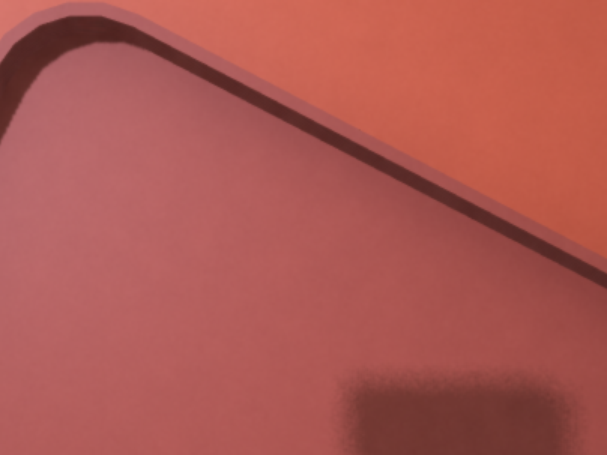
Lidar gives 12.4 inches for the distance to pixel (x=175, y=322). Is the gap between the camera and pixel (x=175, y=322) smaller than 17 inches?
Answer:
Yes
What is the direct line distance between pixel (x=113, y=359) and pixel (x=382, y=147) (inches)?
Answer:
About 6.3 inches
